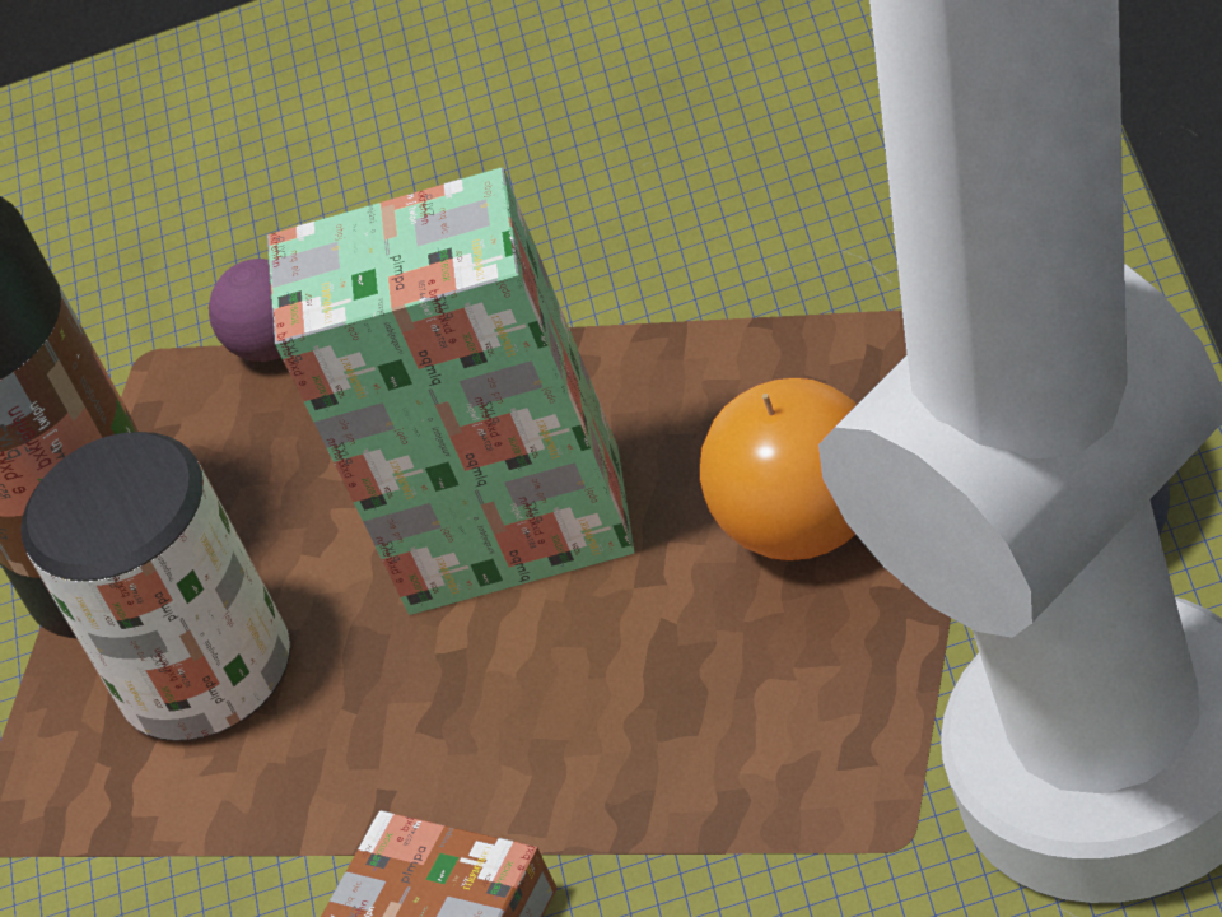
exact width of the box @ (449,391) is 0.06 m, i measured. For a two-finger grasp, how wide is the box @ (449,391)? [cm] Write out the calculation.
Actual size = 6.0 cm, as given
There's nothing to calculate: the width is 6.0 cm.
